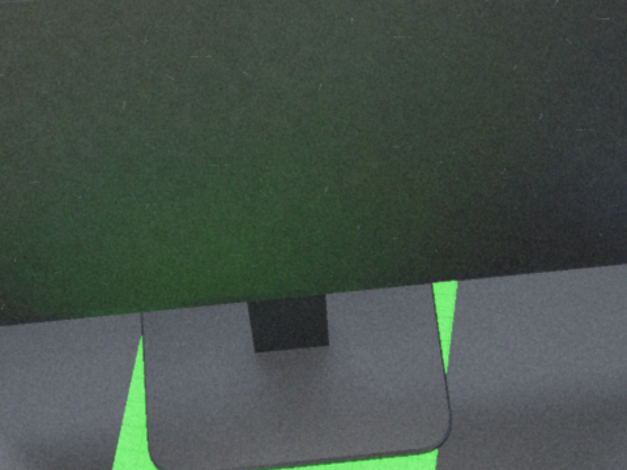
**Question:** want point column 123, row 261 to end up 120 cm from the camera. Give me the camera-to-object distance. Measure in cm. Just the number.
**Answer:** 115

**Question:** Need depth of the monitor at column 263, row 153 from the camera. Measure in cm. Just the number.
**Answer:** 105

